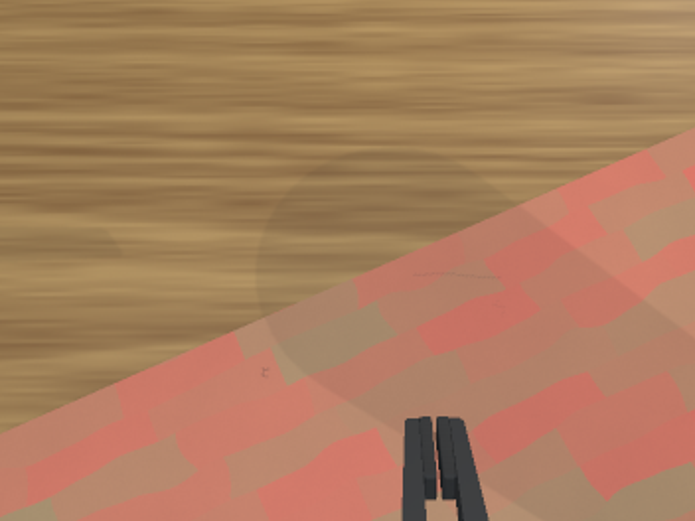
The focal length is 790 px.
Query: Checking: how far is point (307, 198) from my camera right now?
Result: 24 cm
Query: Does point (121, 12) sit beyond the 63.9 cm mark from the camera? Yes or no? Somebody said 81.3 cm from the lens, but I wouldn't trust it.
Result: no
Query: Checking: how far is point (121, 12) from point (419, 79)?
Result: 10.6 cm
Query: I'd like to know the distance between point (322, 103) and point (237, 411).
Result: 10.1 cm
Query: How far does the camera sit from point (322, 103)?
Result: 25.3 cm
